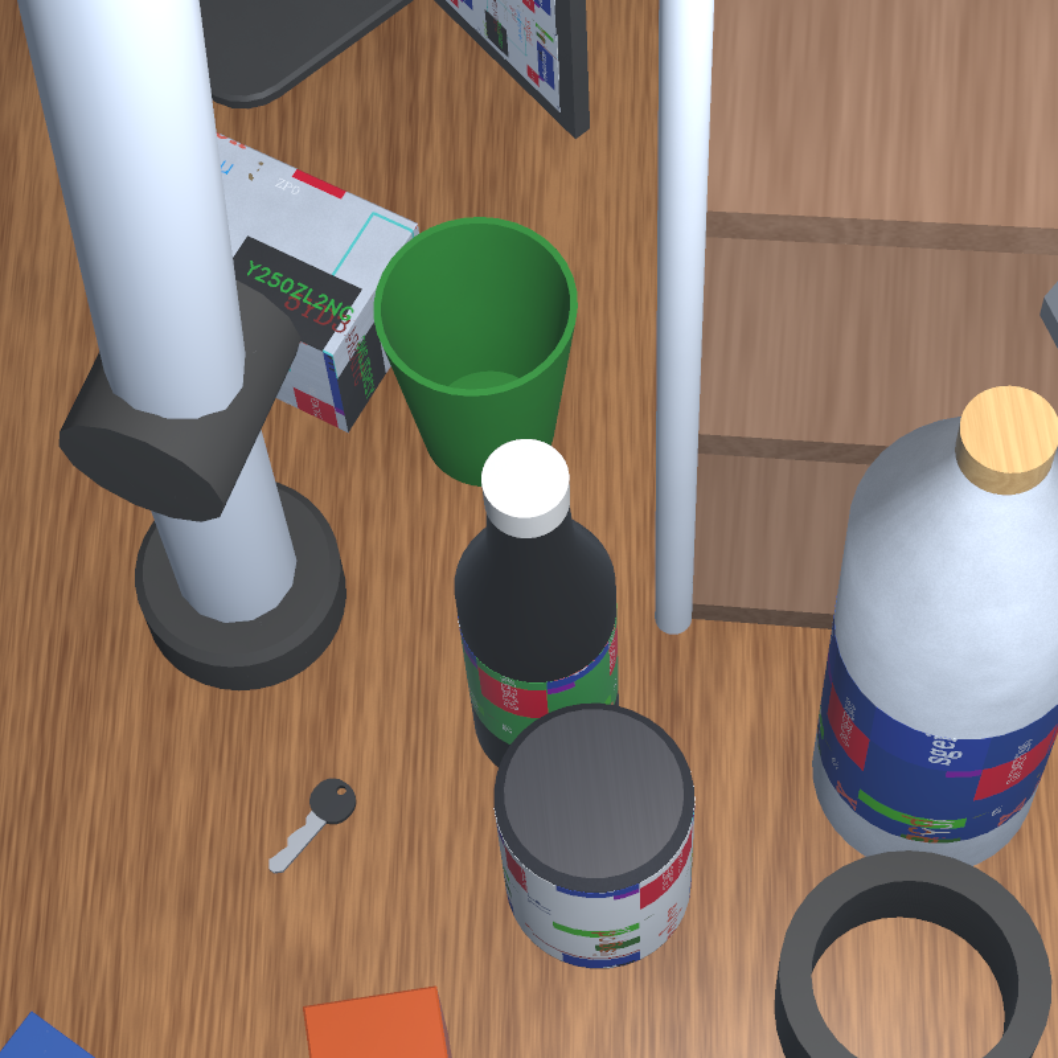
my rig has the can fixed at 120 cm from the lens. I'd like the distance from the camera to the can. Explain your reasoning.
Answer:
Distance from the camera ≈ 120.0 cm, as given
Answer: 120.0 cm
